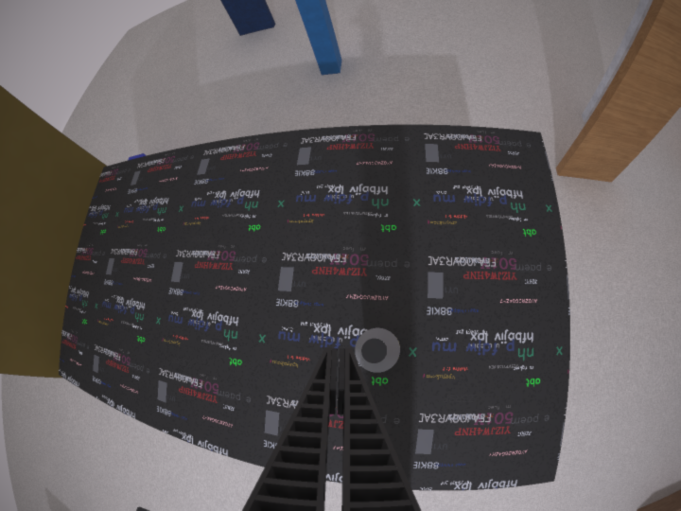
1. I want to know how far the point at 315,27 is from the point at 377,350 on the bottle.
approx 1917 millimetres
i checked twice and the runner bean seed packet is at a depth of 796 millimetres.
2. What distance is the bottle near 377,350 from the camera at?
Looks like 347 millimetres.
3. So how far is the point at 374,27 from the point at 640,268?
Roughly 2530 millimetres in a straight line.
